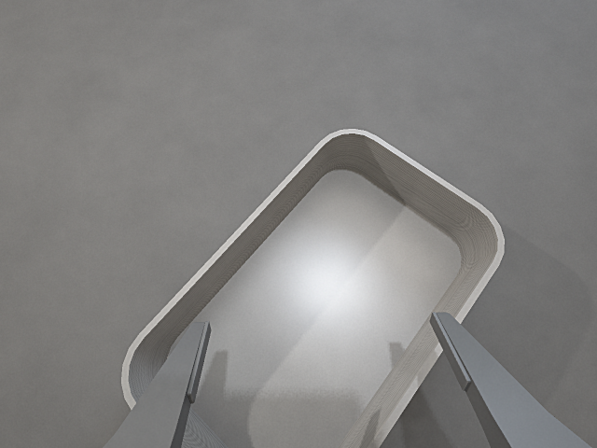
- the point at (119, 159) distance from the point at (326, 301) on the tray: 17.2 centimeters
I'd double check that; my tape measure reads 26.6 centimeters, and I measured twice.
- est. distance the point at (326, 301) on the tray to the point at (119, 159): 26.6 centimeters
